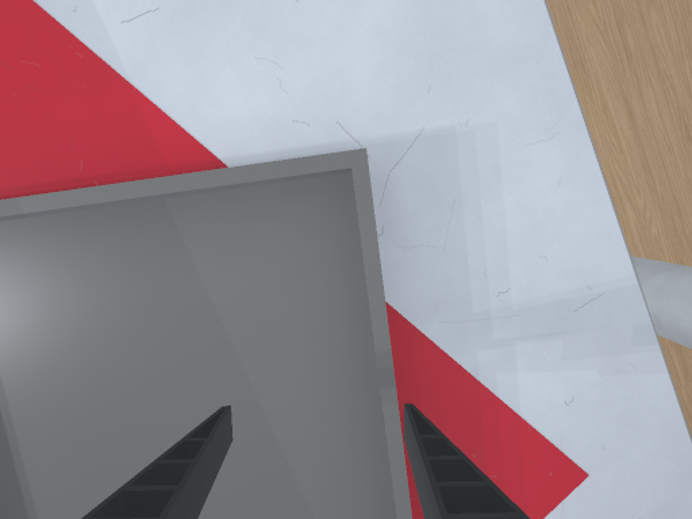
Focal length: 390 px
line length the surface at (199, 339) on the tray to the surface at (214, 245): 0.047 m
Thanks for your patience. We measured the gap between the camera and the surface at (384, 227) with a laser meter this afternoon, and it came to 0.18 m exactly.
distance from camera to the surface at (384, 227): 0.18 m
